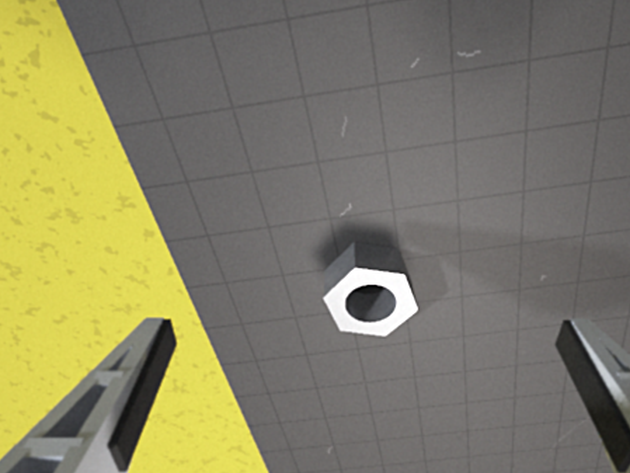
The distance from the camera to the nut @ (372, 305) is 19.7 centimeters.
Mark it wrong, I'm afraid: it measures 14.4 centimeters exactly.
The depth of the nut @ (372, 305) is 14.4 centimeters.
